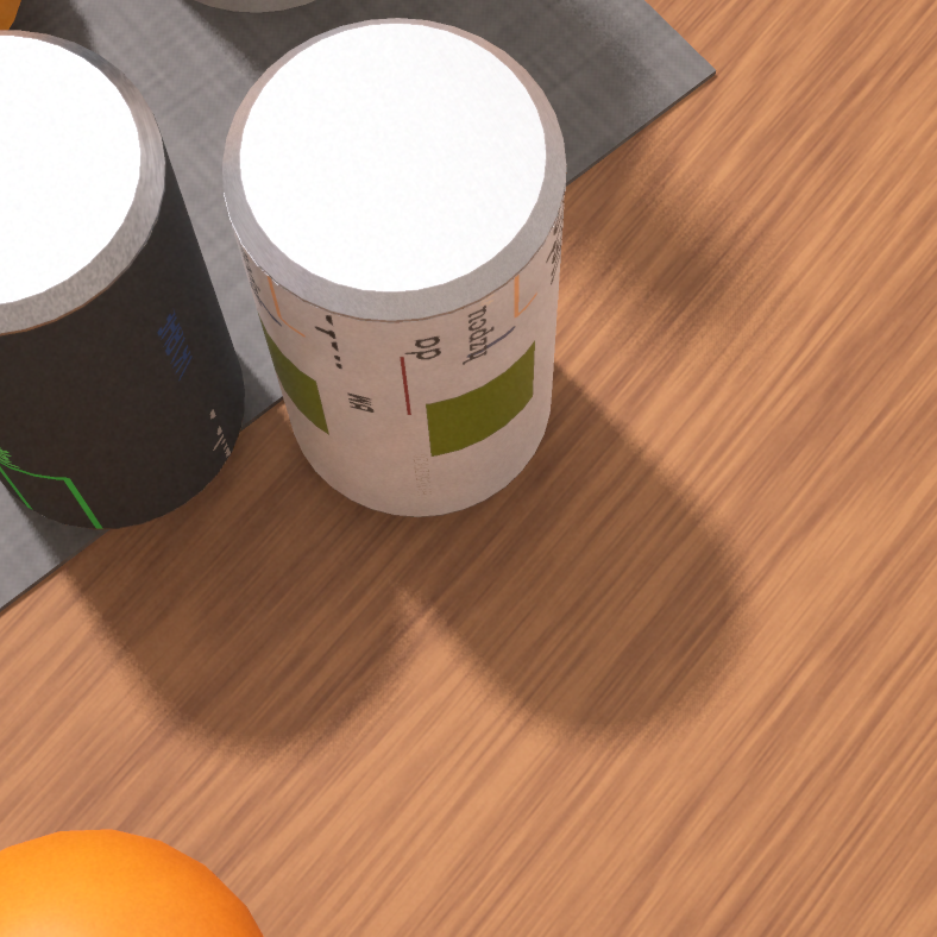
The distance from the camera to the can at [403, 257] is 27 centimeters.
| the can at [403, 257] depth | 27 centimeters. |
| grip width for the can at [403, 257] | 5.2 centimeters. |
